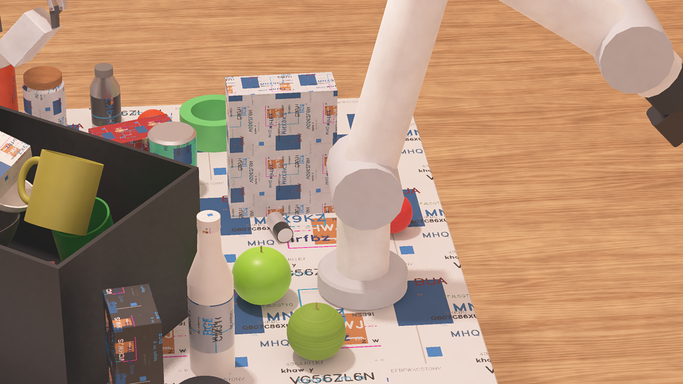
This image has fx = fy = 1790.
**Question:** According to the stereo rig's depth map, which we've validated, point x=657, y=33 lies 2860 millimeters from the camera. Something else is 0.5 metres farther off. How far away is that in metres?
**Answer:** 3.36

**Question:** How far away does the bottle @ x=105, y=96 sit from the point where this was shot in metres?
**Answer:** 3.6

